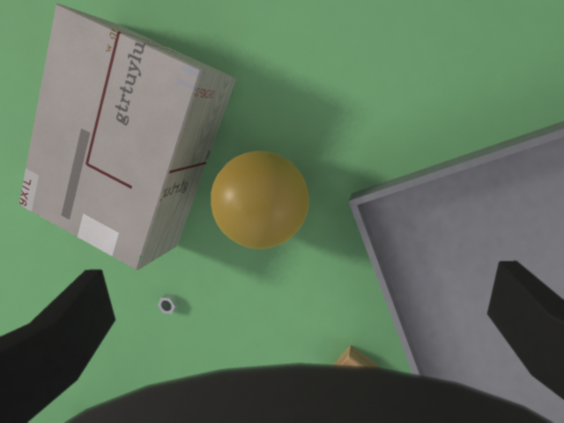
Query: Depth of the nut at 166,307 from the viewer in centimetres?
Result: Roughly 29 cm from the viewpoint.
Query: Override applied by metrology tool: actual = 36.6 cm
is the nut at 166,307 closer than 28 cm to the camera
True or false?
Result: False
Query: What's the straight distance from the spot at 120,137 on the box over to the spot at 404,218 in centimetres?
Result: Straight line: 21.6 cm.
